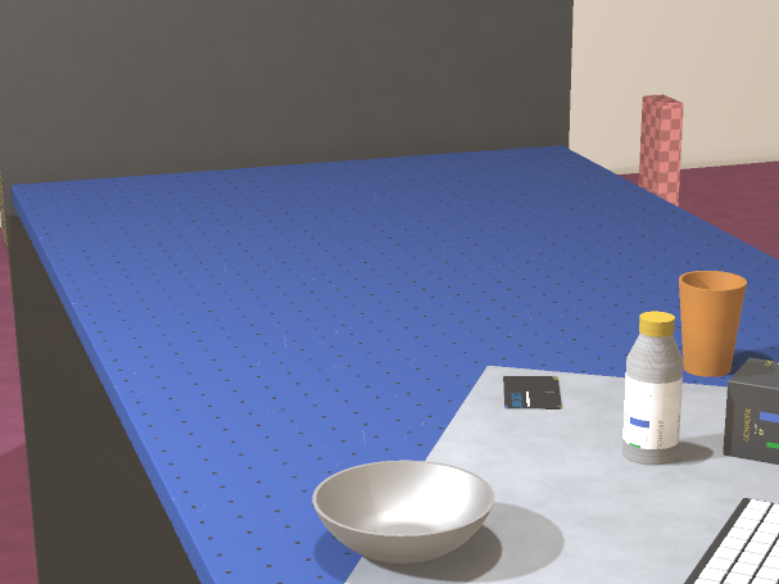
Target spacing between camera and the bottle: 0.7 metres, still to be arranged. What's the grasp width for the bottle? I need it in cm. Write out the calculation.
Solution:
Distance from the camera ≈ 145.4 cm
Opposite edges: (625, 387), (681, 390)
Size in pixels = sqrt((681 - 625)^2 + (390 - 387)^2) = 56 px
Focal length ≈ 1690 px
Real size = distance from the camera * size in pixels / focal length = 145.4 * 56 / 1690 = 4.8 cm
